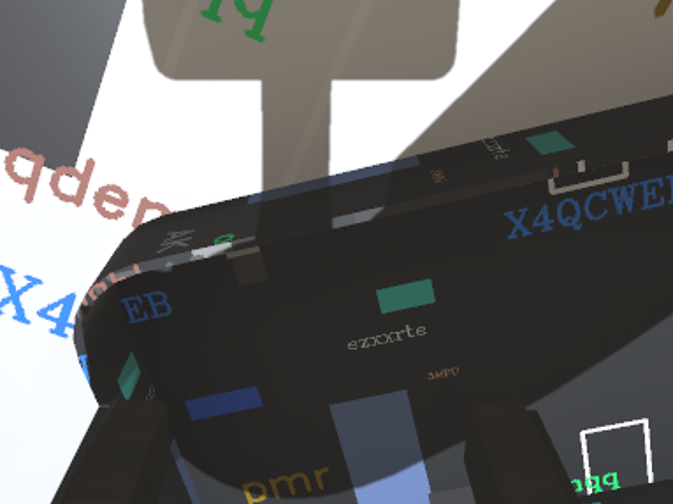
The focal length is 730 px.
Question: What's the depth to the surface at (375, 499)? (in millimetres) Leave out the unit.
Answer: 227

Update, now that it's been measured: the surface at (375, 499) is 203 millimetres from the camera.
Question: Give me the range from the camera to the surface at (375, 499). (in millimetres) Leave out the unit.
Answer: 203

